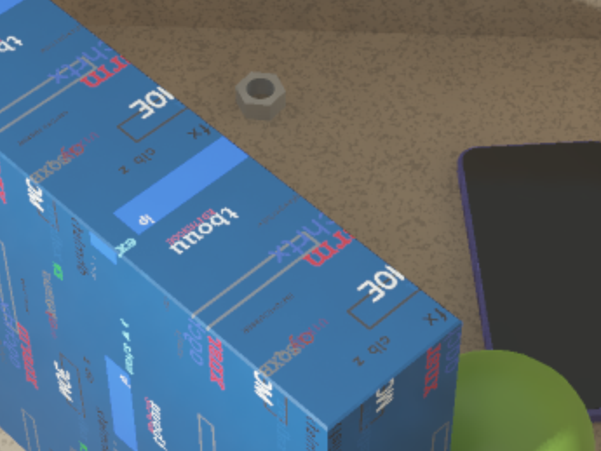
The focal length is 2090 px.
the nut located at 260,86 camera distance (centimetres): 93
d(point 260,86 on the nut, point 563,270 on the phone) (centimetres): 17
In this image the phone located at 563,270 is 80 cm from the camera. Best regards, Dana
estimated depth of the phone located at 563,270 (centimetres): 80
